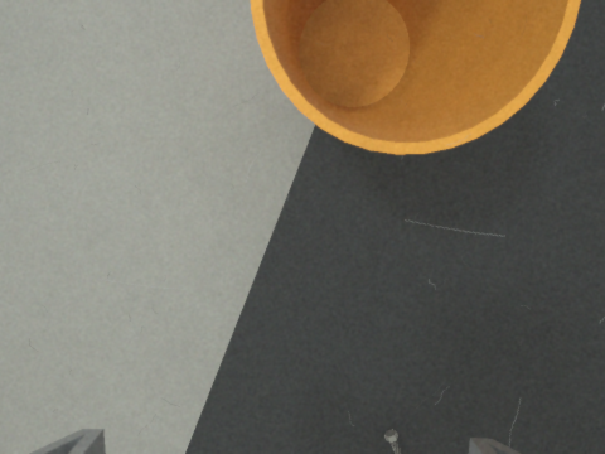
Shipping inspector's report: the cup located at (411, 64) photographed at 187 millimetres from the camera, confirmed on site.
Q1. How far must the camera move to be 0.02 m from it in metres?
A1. 0.167 m

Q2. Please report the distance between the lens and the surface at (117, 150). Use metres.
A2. About 0.199 m

